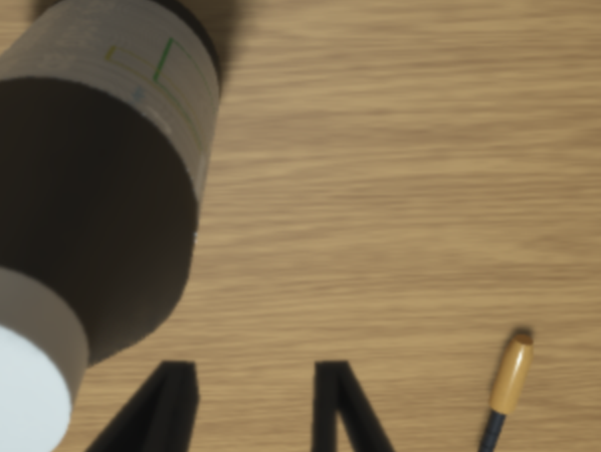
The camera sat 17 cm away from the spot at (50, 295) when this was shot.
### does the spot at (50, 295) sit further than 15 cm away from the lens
yes

